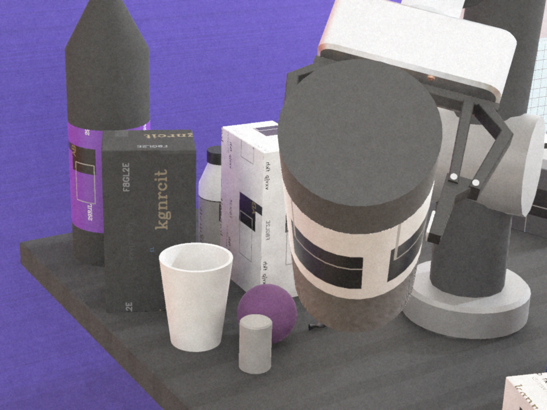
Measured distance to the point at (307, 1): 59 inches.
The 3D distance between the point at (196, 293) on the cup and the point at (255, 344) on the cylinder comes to 2.8 inches.
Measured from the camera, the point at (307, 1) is 59 inches away.
